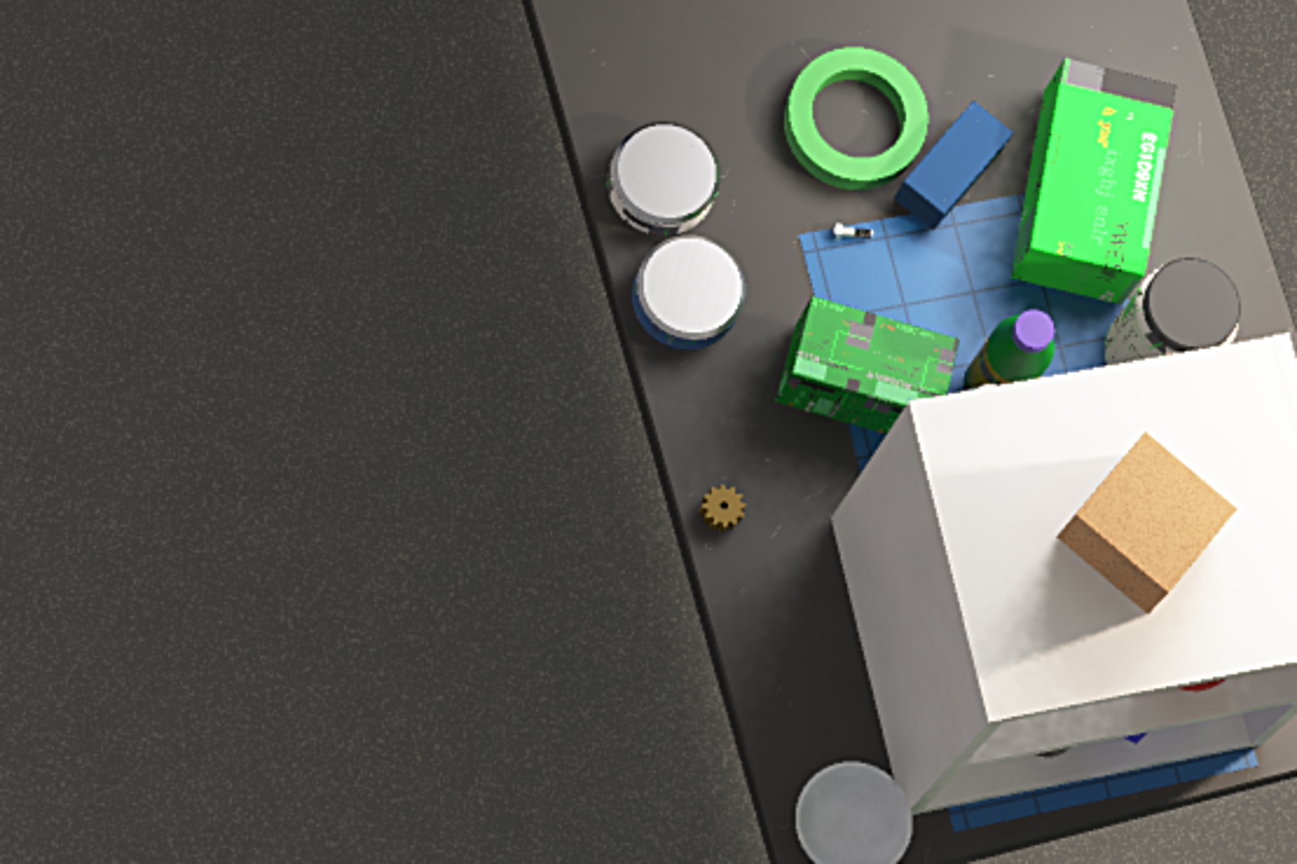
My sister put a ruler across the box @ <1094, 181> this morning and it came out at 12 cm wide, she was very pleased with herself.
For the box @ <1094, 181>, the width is 12 cm.
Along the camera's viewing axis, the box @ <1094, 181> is 454 cm out.
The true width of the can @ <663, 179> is 10 cm.
